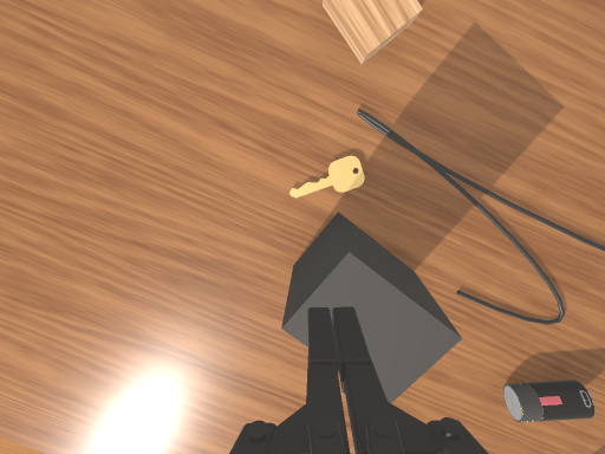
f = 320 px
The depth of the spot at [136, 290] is 10 inches.
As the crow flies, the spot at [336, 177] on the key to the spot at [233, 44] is 4 inches.
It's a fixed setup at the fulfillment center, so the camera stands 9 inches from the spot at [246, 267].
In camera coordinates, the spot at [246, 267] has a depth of 9 inches.
